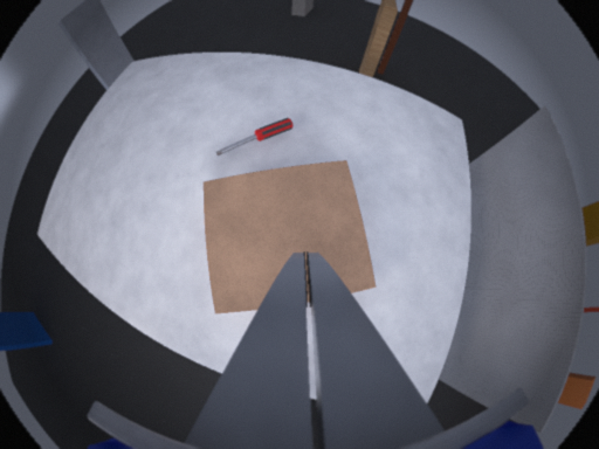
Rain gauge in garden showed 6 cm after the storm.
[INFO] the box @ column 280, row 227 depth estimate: 27 cm
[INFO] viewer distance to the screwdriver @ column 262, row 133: 33 cm
